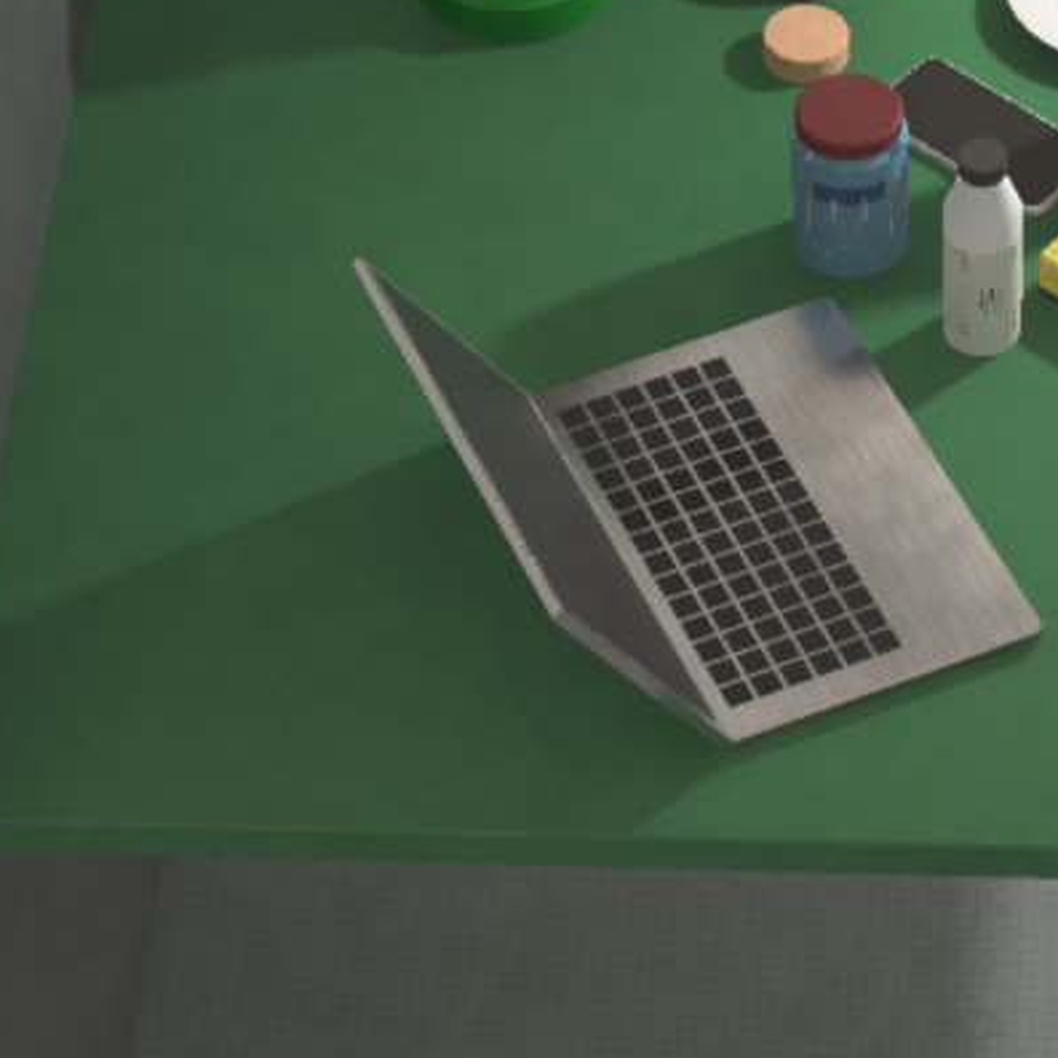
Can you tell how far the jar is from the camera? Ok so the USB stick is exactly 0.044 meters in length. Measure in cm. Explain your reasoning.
True size ≈ 7.1 cm
Edge pixels: (792, 174), (907, 174)
Size in the image = 907 − 792 = 115 px
Focal length ≈ 5670 px
Distance = focal length × true size / size in the image = 5670 × 7.1 / 115 = 350.1 cm
